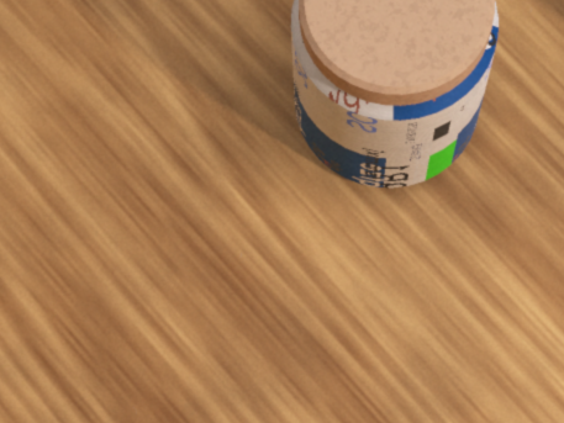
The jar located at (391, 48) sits 59.1cm from the camera.
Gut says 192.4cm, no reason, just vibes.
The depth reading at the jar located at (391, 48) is 59.1cm.
